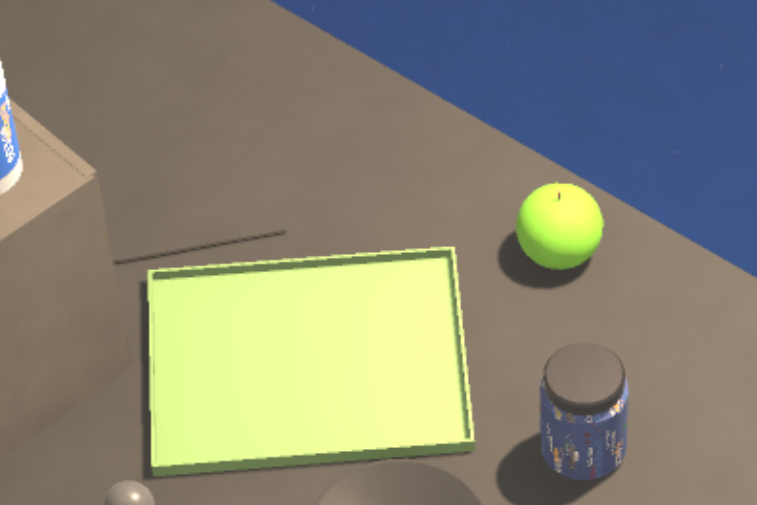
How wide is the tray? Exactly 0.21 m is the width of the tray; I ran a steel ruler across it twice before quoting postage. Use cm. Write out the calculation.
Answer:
True size ≈ 21.0 cm (from the question)
No estimate is needed, so the answer is 21.0 cm.
